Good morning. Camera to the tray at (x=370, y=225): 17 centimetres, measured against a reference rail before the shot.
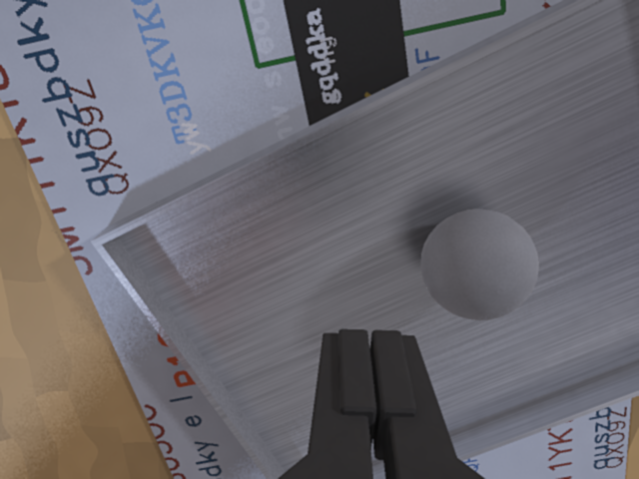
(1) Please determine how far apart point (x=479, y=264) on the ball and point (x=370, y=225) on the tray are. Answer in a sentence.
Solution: Taking depth into account, point (x=479, y=264) on the ball and point (x=370, y=225) on the tray are 4.6 centimetres apart.
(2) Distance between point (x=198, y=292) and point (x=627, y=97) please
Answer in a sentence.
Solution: Measured in 3D, the distance from point (x=198, y=292) to point (x=627, y=97) is 17.1 centimetres.
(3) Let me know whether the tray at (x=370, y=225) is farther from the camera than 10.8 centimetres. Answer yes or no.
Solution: yes
